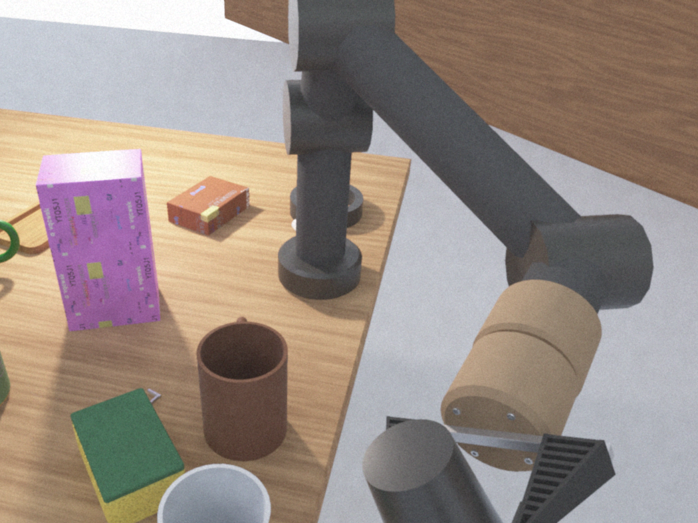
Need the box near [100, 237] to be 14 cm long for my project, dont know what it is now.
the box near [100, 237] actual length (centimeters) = 17.7
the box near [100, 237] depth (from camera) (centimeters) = 61.6
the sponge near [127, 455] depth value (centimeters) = 49
